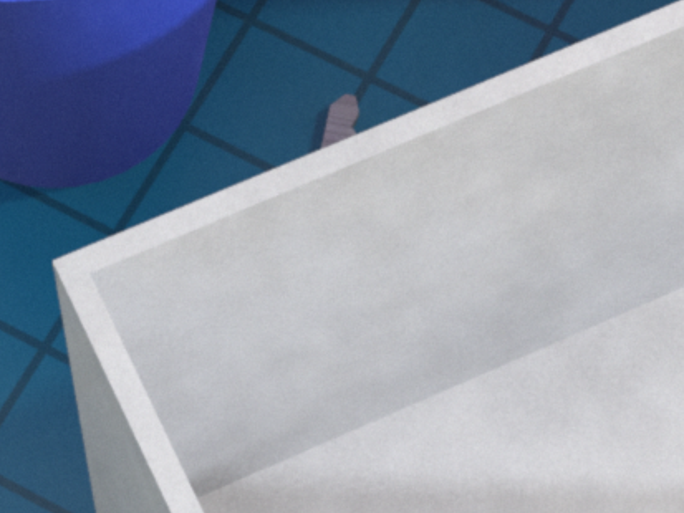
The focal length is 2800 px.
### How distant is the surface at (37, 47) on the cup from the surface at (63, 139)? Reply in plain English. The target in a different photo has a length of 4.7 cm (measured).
About 5 cm.

